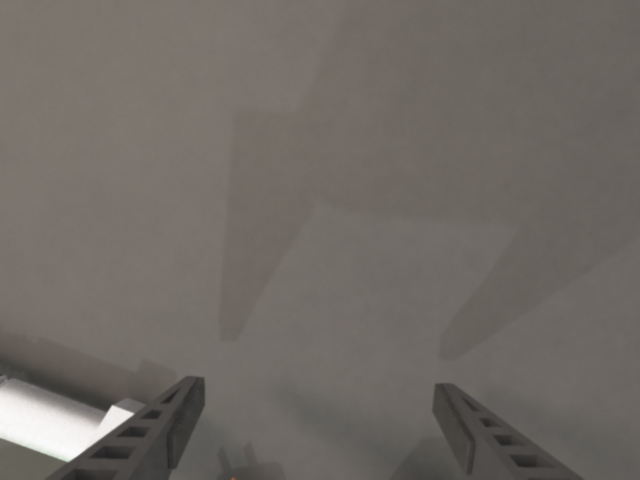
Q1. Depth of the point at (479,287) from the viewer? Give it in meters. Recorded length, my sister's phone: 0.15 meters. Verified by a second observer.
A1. 0.144 m

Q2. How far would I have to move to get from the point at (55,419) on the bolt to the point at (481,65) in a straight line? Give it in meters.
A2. 0.201 m

